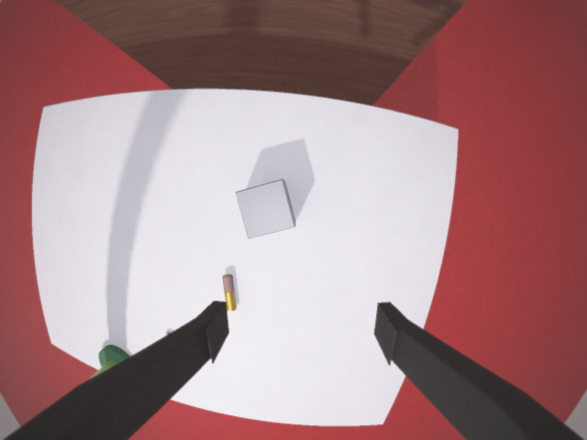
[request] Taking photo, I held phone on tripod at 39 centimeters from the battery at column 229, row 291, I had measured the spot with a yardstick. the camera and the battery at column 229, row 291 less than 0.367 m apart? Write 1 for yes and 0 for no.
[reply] 0
